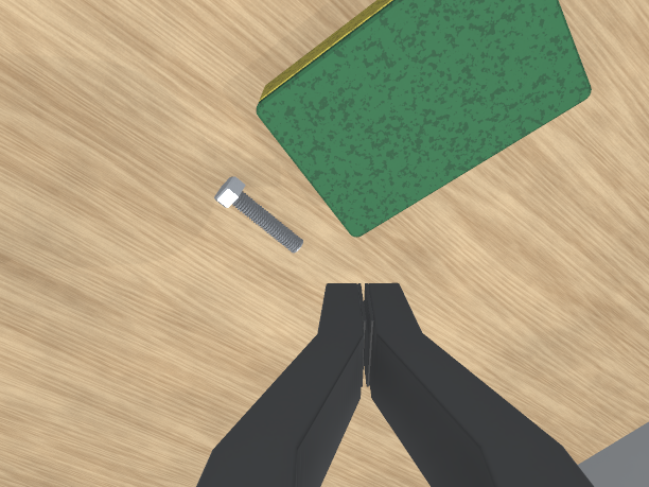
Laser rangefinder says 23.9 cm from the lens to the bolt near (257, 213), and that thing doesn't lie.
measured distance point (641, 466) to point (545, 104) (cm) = 61.3
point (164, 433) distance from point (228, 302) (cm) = 13.5
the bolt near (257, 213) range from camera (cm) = 23.9
